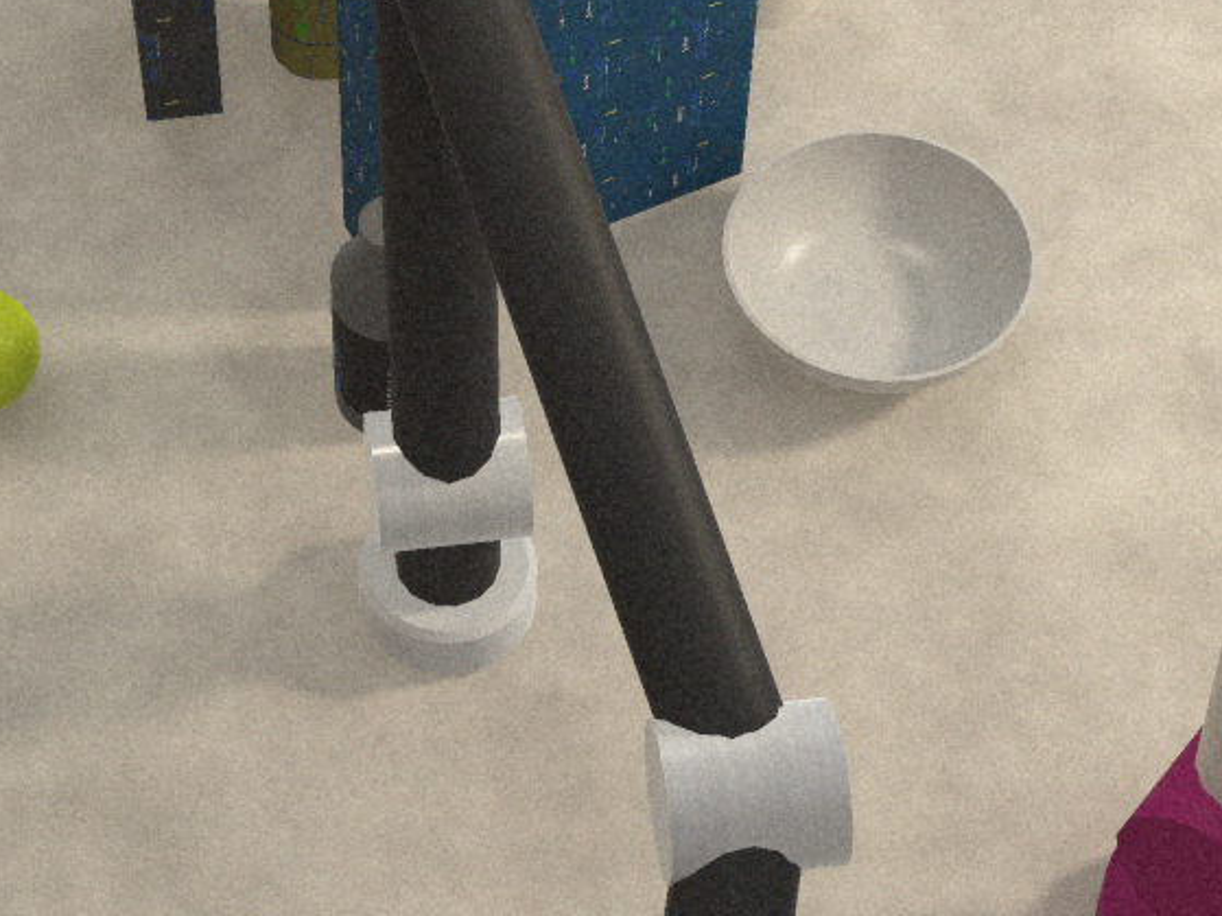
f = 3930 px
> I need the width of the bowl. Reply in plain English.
roughly 0.15 m
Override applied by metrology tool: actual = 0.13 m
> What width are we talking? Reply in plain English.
It's 0.13 m.
